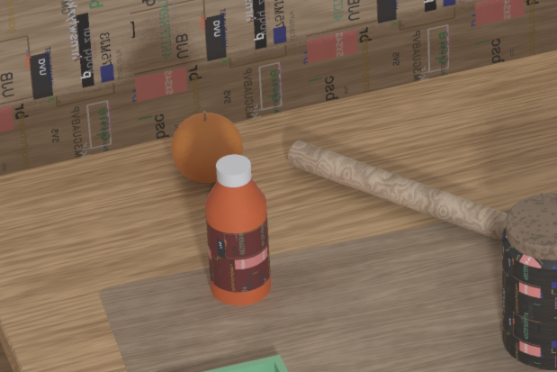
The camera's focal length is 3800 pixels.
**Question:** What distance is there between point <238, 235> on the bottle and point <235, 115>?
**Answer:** about 0.6 m

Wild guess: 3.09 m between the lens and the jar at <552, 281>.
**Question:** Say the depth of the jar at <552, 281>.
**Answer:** about 3.18 m

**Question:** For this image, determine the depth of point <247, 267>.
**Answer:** about 3.31 m

